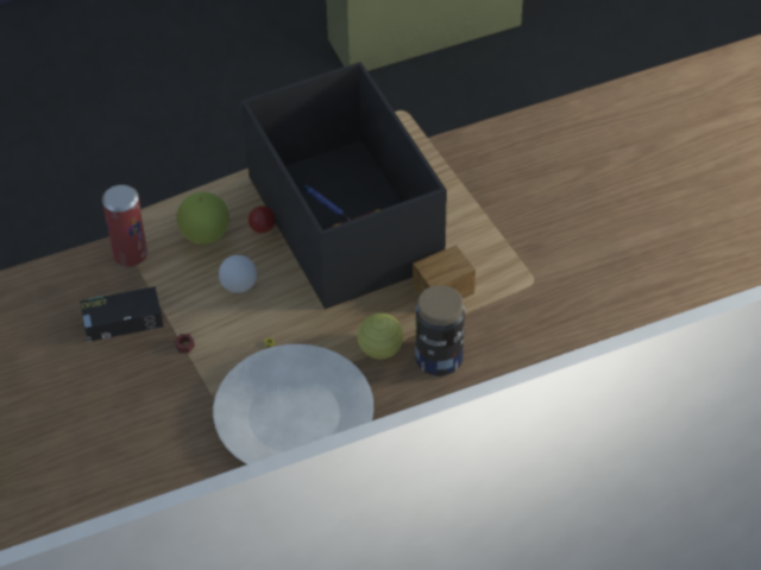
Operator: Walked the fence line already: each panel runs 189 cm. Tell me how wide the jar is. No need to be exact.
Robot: 7 cm
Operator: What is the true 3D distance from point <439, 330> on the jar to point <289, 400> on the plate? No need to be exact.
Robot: 24 cm
